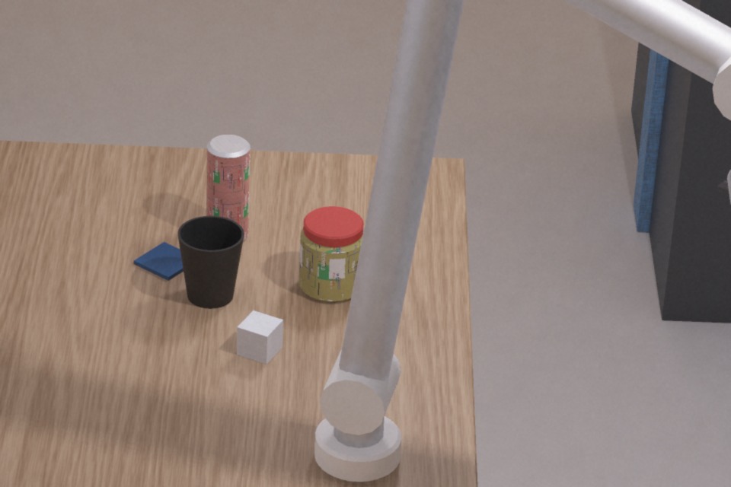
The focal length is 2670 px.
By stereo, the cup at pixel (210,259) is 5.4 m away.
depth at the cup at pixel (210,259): 5.4 m
